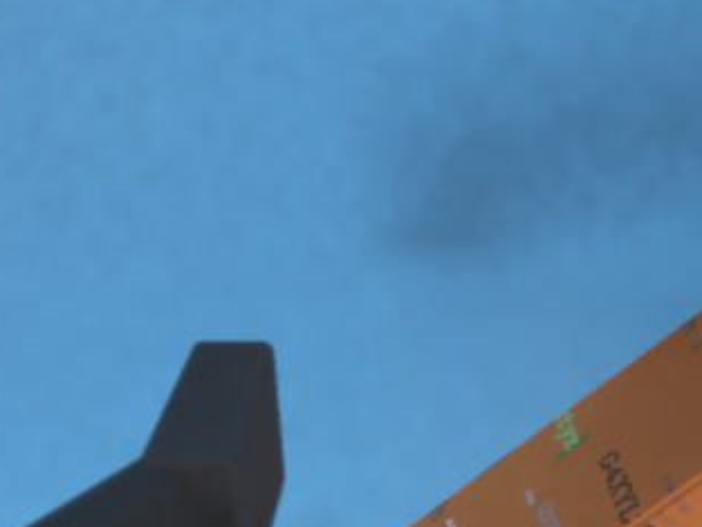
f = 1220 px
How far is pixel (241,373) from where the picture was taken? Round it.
14 centimeters
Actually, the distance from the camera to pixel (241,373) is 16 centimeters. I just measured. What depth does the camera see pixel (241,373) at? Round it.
16 centimeters
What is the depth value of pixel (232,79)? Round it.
21 centimeters
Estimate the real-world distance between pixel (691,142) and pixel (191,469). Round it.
12 centimeters
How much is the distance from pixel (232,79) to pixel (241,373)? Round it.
7 centimeters
